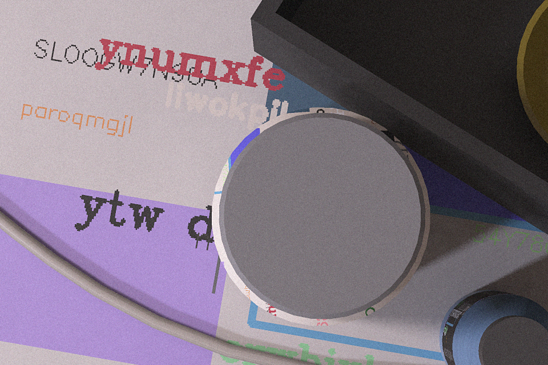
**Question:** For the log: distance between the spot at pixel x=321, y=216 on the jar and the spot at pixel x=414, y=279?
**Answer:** 15.1 cm

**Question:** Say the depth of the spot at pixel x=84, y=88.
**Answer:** 80.5 cm

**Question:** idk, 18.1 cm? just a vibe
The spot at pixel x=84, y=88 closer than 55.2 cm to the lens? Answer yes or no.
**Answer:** no

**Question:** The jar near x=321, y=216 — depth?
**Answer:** 66.2 cm

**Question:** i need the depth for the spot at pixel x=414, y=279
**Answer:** 80.2 cm

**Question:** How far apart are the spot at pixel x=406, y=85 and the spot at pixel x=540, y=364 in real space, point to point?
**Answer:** 16.4 cm

